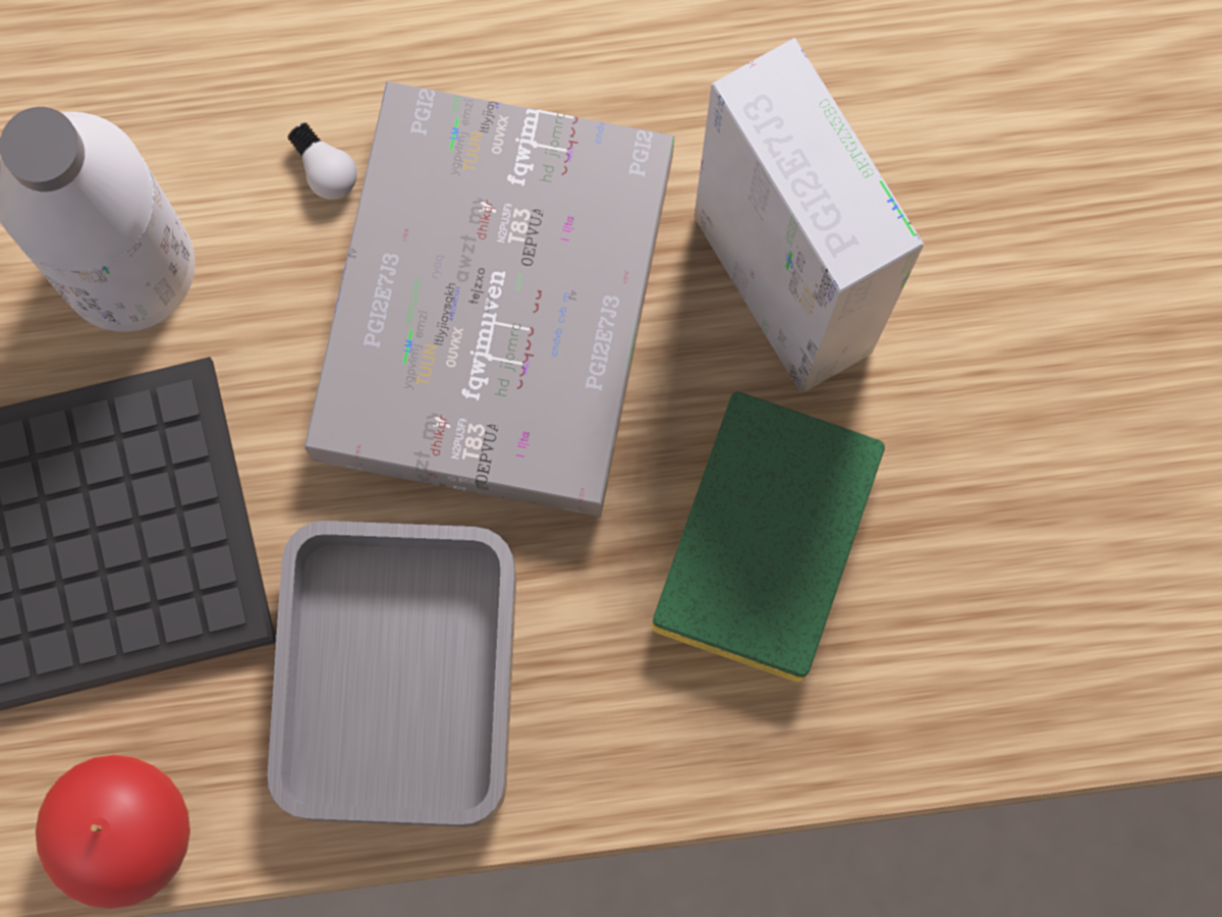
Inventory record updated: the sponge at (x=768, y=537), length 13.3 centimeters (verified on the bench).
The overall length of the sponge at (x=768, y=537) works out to 13.3 centimeters.
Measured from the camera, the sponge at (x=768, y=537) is 125.1 centimeters away.
